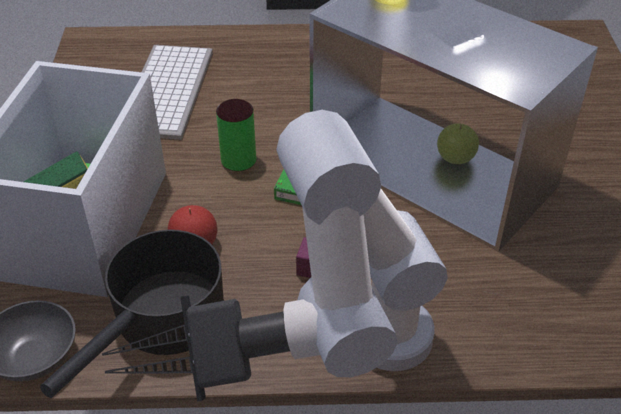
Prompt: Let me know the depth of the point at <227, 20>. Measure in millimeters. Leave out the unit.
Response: 3670

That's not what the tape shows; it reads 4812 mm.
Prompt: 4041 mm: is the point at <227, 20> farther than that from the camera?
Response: yes

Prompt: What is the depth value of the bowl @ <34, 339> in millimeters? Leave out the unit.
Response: 1625

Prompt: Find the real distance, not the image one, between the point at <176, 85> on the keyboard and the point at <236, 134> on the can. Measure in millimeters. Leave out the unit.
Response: 397

